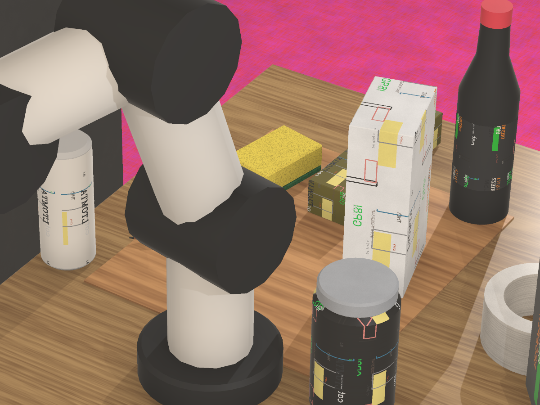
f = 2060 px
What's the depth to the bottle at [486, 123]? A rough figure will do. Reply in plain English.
I'd say 198 cm.
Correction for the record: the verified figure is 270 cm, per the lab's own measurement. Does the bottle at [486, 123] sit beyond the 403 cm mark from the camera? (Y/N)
N
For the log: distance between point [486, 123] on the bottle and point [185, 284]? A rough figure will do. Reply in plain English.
It comes to 53 cm.
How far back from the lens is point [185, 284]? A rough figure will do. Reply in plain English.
That's 239 cm.
